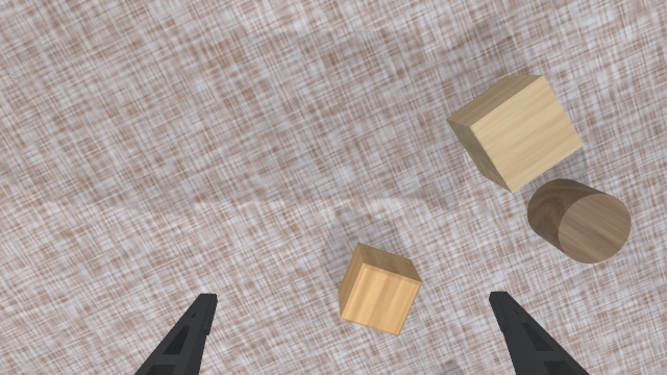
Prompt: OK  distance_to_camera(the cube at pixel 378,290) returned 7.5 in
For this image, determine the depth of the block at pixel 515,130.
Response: 6.7 in.

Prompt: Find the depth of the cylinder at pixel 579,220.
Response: That's 7.3 in.

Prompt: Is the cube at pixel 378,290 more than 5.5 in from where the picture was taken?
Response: Yep.

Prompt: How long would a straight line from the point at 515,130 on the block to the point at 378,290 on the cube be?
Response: It comes to 3.3 in.

